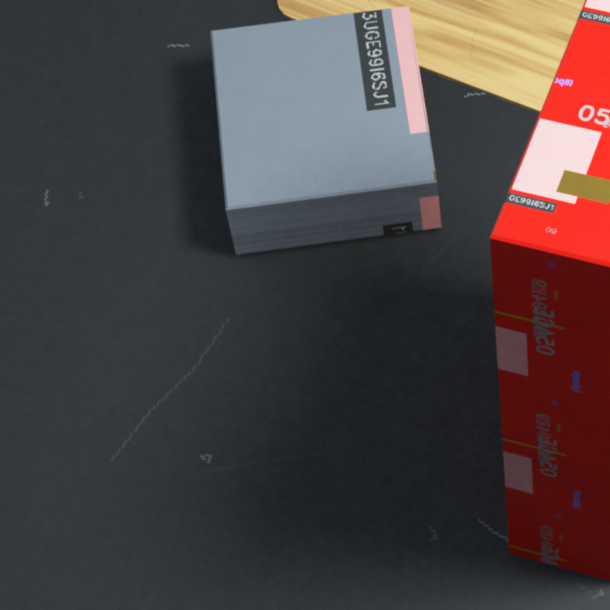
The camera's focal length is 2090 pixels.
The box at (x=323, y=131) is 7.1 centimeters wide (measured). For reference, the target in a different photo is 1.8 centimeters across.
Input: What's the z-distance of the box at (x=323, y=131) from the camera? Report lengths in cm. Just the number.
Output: 71.4
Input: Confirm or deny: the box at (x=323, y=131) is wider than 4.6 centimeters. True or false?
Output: True
